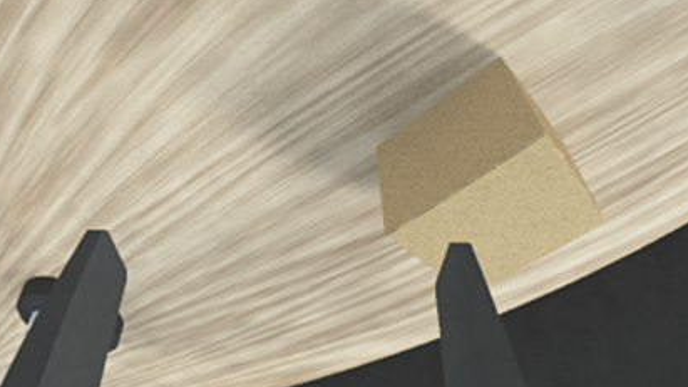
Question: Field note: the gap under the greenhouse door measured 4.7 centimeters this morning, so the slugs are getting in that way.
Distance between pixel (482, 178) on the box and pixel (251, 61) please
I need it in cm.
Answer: 10.2 centimeters

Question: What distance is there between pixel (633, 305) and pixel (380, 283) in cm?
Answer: 48.3 centimeters

